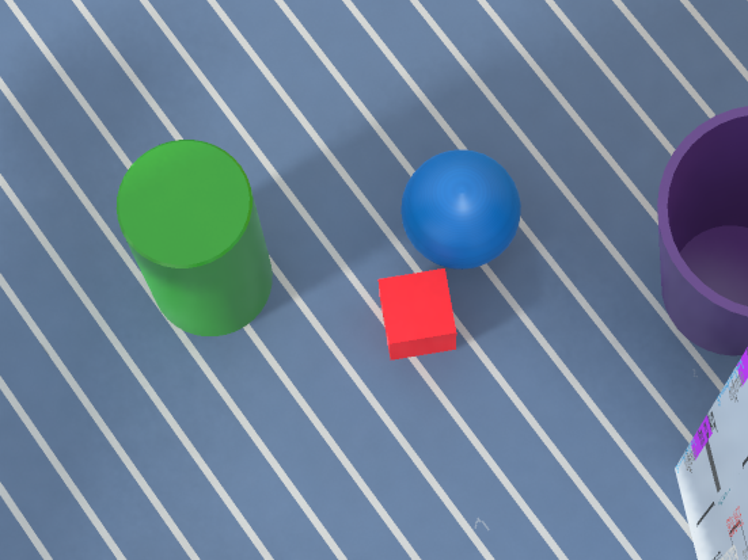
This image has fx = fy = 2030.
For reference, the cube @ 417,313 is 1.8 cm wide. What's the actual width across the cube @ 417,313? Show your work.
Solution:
True span ≈ 1.8 cm (given)
There's nothing to calculate: the width is 1.8 cm.
